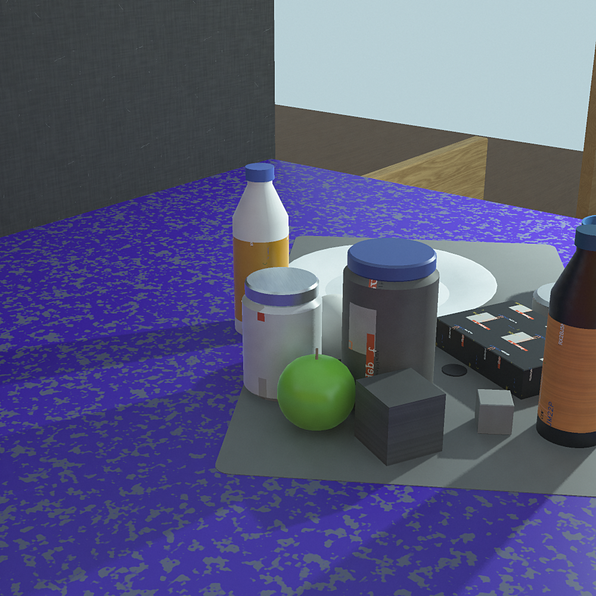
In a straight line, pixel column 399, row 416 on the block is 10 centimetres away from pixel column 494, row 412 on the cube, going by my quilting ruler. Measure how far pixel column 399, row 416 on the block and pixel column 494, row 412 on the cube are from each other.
10 centimetres
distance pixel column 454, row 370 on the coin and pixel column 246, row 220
25.4 centimetres
